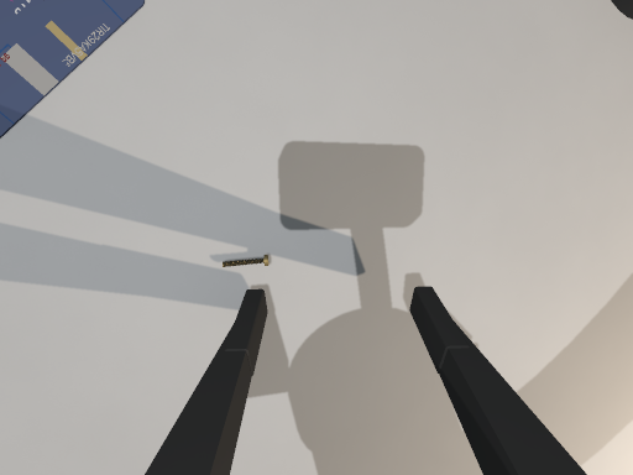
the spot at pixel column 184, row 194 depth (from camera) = 117 millimeters
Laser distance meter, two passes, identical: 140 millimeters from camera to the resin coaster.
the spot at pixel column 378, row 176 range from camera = 135 millimeters
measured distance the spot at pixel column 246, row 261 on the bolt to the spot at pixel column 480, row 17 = 176 millimeters
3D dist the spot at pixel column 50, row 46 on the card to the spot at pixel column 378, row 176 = 149 millimeters
